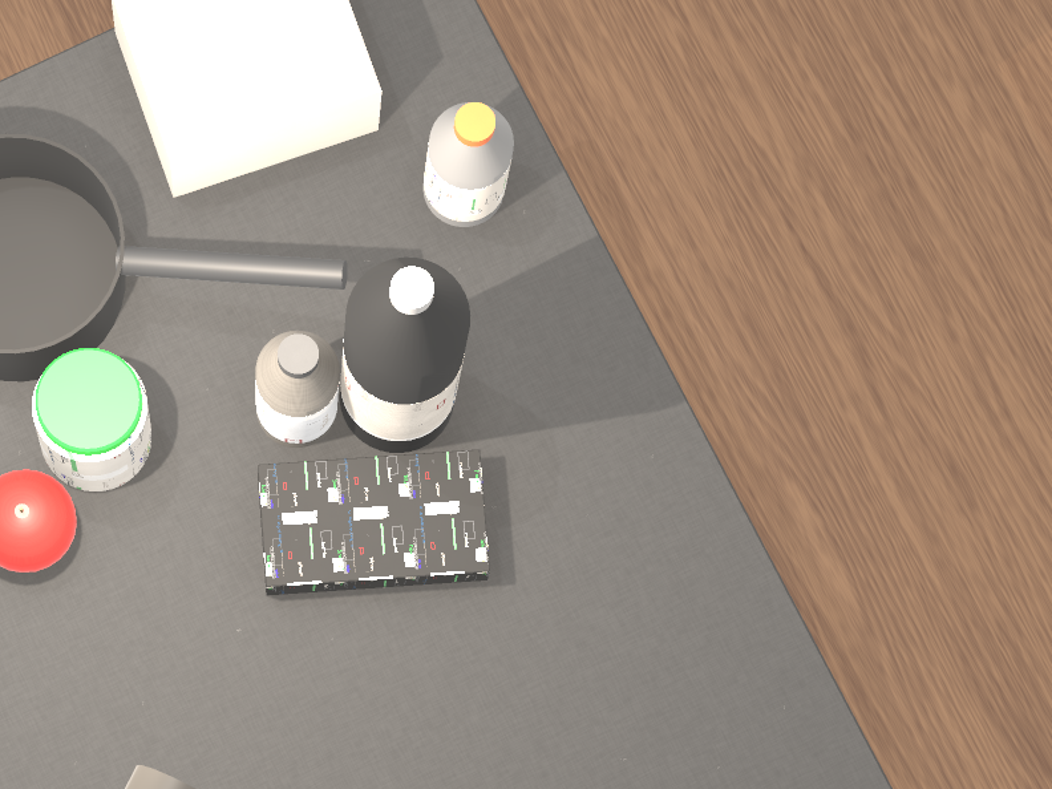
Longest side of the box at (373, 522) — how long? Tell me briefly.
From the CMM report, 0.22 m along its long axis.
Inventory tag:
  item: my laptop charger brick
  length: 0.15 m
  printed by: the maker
The true length of the box at (373, 522), not its pixel size, is 0.22 m.
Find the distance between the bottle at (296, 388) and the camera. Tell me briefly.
The range from the camera to the bottle at (296, 388) is 3.6 m.
